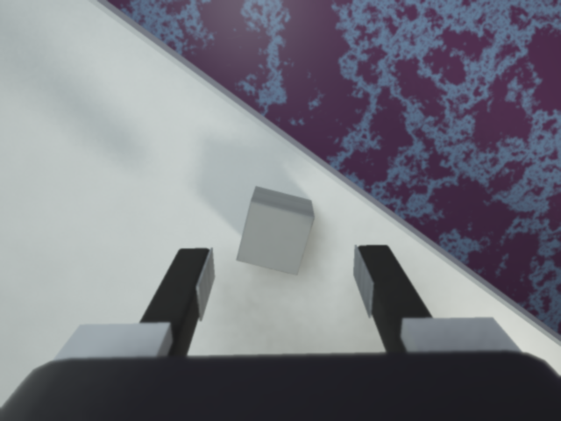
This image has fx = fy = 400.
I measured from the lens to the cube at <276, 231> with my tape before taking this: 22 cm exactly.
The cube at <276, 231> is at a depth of 22 cm.
